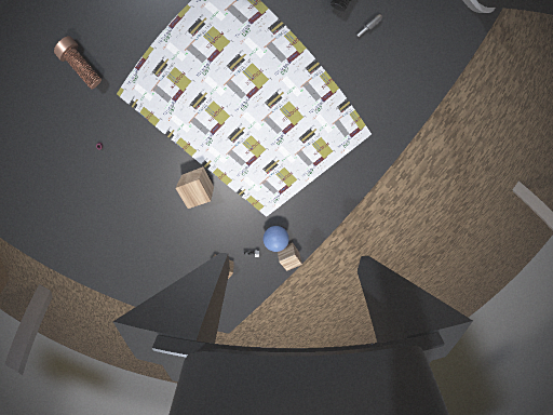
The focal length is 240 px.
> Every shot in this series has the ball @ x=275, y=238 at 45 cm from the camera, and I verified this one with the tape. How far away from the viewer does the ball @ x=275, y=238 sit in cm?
45 cm
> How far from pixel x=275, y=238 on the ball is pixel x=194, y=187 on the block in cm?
17.5 cm
